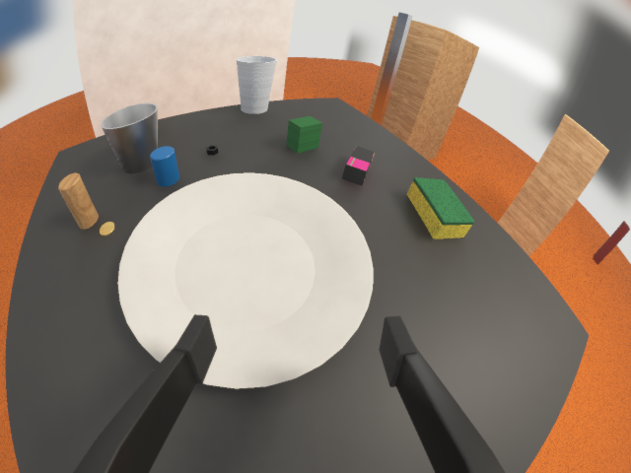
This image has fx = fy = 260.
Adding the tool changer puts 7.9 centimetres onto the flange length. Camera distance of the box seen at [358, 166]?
33.7 centimetres

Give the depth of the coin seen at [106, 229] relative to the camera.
23.3 centimetres

